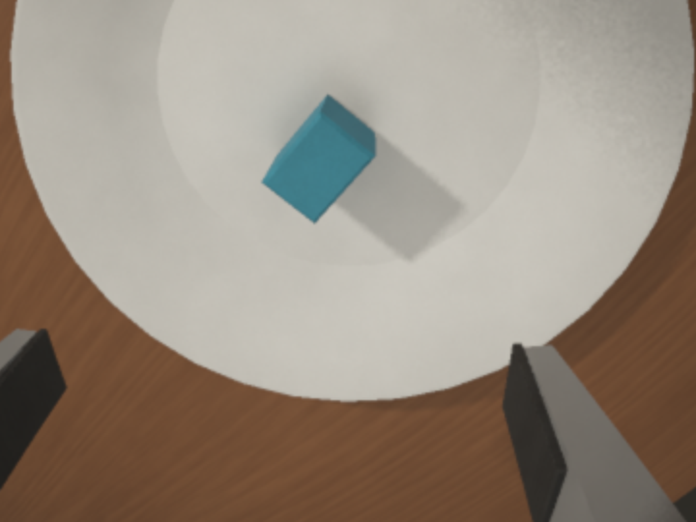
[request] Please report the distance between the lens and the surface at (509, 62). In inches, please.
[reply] approx. 6.7 in
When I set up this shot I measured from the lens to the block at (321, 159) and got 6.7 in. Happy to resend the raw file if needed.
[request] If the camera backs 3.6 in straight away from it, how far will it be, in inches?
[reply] 10.3 in
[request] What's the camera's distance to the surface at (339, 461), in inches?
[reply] approx. 11.2 in
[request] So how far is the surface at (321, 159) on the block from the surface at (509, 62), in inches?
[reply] approx. 3.1 in
